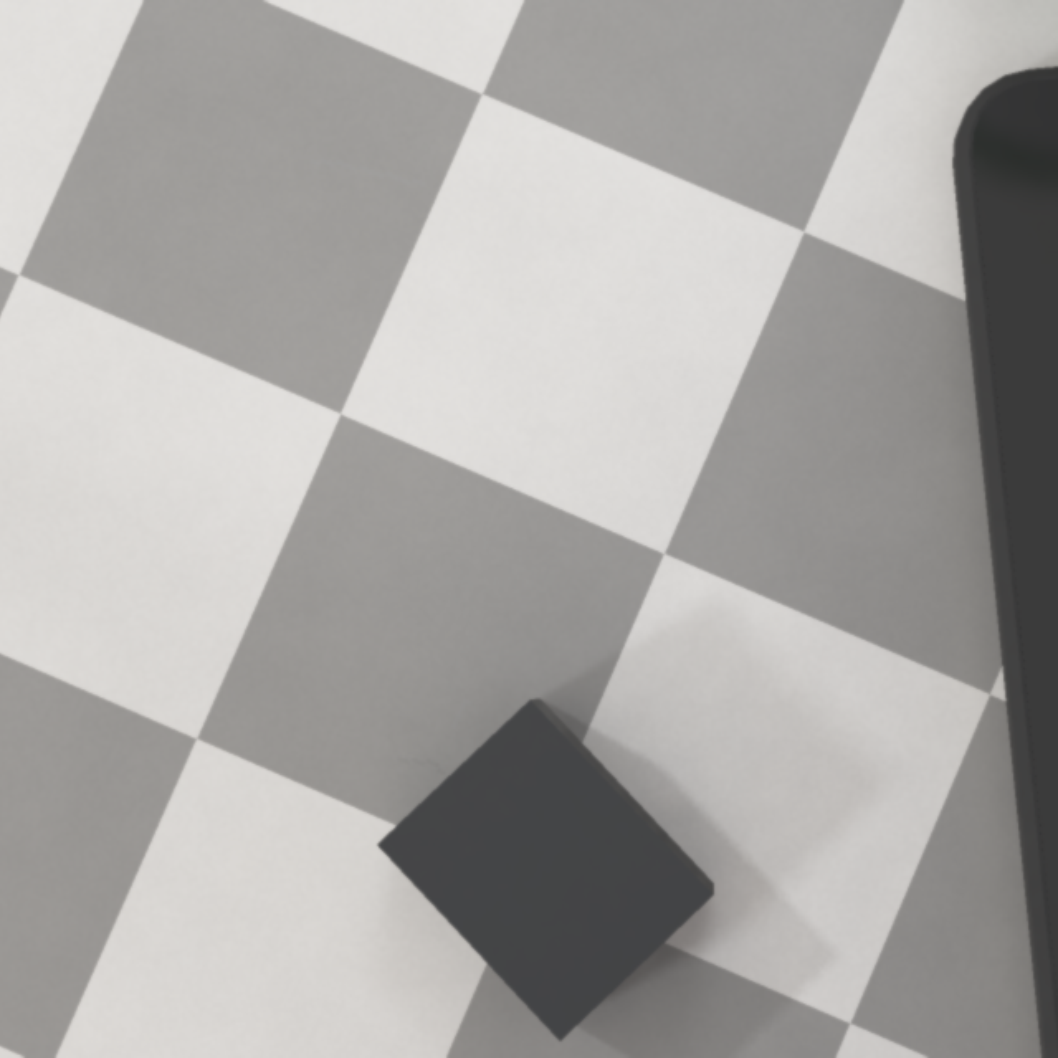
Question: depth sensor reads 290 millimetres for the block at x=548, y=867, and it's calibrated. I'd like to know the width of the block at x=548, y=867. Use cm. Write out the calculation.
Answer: Distance = 29.0 cm (as stated)
Edges: (456, 770), (639, 964)
Size in the image = √((639 - 456)² + (964 - 770)²) = 267 px
Focal length ≈ 2510 px
Physical size = distance · size in the image / focal length = 29.0 · 267 / 2510 = 3.1 cm
